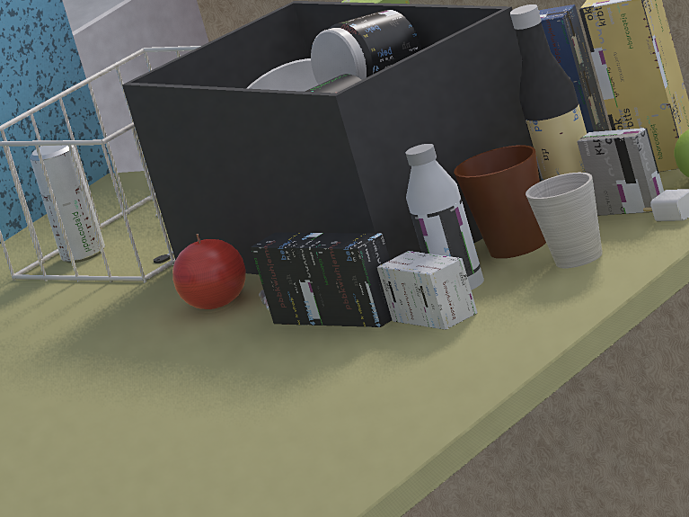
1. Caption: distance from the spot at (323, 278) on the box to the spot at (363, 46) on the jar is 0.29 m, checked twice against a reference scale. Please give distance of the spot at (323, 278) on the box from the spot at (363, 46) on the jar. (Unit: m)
0.29 m
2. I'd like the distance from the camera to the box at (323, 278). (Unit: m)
4.11 m
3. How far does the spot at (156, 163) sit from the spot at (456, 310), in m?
0.47 m
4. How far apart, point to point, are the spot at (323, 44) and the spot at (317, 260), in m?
0.3 m
